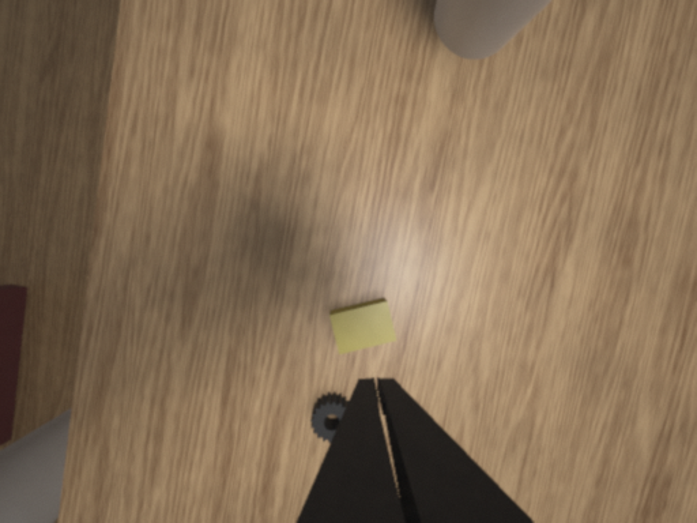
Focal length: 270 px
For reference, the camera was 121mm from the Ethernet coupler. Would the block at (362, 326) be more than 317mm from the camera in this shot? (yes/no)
No.

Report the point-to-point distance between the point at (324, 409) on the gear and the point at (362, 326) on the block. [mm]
~71mm.

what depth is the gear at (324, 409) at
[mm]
~205mm.

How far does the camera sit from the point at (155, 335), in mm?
~214mm.

